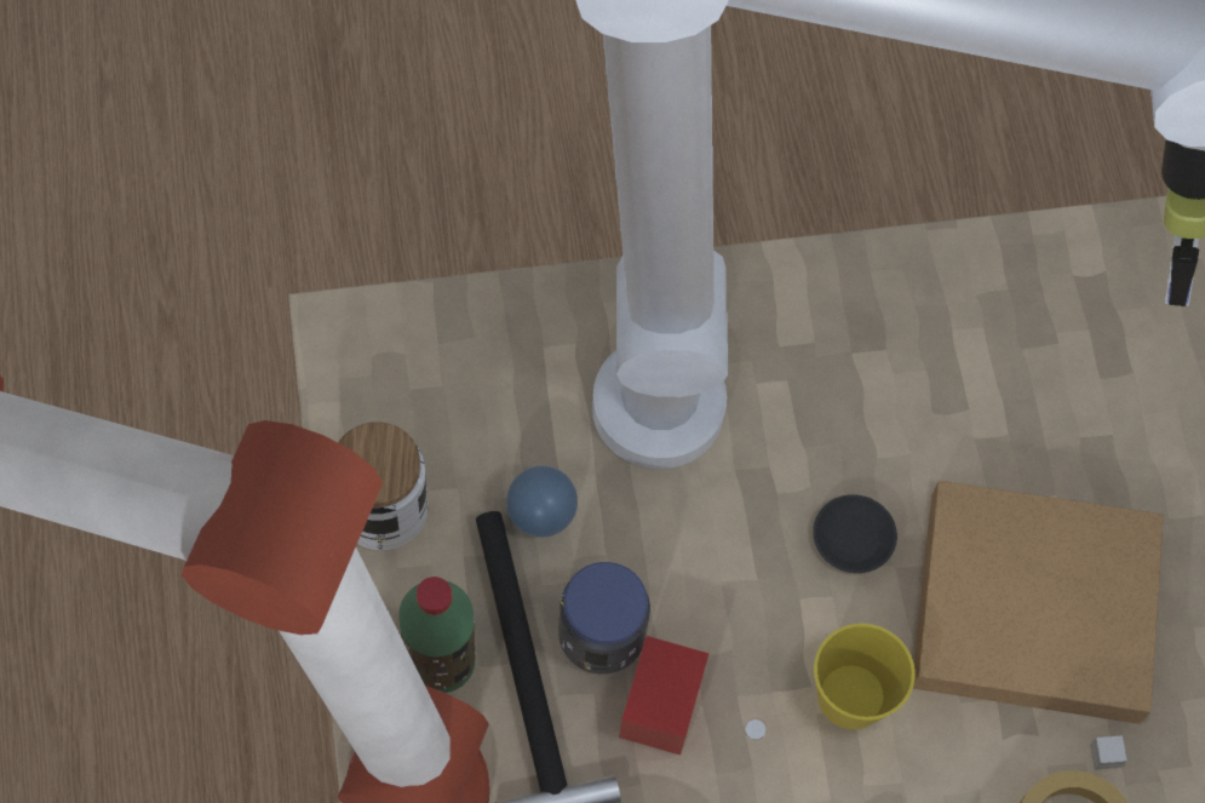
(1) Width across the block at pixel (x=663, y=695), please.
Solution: ~0.2 ft
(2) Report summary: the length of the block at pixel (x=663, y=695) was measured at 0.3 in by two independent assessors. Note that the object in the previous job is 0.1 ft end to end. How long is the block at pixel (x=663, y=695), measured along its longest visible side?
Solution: About 0.3 ft, going by the photo. Is 0.3 in a typo?
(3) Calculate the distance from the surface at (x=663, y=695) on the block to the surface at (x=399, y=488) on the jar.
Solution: ~1 ft
